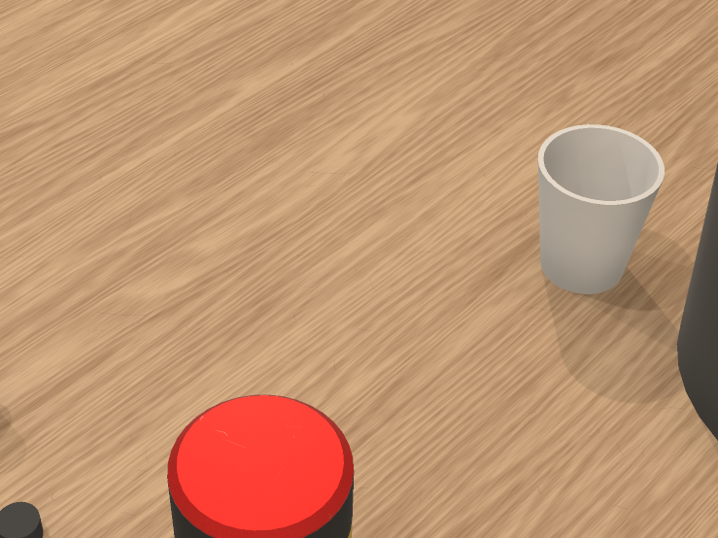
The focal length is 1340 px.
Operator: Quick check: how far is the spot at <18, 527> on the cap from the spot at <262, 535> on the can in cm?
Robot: 16.7 cm
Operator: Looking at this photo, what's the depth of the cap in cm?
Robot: 62.1 cm
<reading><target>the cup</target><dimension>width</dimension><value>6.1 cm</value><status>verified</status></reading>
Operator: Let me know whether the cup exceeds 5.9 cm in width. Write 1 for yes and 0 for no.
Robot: 1
